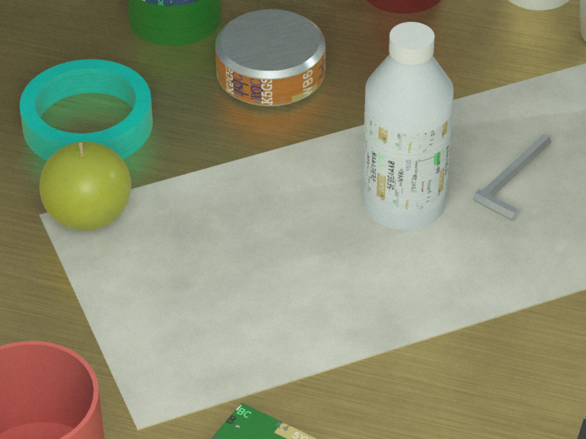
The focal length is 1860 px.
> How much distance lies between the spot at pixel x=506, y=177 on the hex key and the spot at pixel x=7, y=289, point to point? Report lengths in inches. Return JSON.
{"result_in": 14.5}
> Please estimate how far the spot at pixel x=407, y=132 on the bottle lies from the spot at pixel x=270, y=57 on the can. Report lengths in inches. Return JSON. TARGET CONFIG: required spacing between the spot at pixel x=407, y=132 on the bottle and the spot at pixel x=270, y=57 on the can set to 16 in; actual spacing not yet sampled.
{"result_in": 7.5}
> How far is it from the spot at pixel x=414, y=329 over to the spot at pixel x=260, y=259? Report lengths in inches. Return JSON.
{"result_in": 4.9}
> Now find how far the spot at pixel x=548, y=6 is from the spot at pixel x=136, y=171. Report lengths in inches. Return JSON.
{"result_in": 14.9}
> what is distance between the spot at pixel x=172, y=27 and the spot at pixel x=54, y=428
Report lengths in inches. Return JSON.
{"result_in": 15.9}
